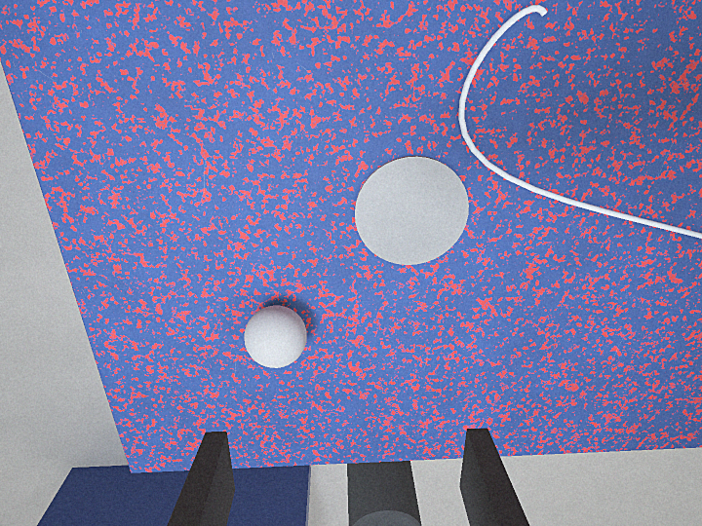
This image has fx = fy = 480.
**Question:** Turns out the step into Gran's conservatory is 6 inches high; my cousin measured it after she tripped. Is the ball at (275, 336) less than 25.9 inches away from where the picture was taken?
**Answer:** yes

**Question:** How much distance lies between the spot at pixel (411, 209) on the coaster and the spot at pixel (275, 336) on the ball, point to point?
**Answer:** 6.3 inches

